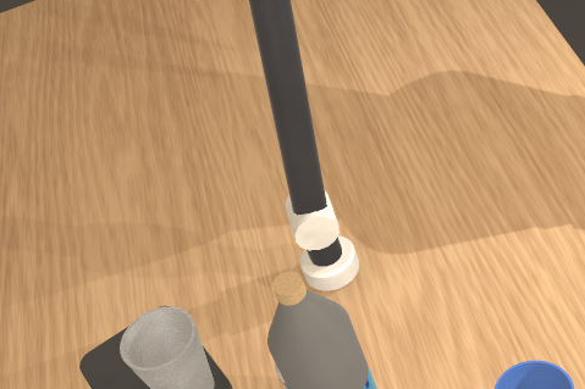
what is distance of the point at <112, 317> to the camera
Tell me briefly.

Roughly 1.496 m from the viewpoint.

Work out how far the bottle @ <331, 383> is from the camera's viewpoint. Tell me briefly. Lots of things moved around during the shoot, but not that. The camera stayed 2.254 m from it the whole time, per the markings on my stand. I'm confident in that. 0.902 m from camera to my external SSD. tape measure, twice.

It's 2.254 m away.

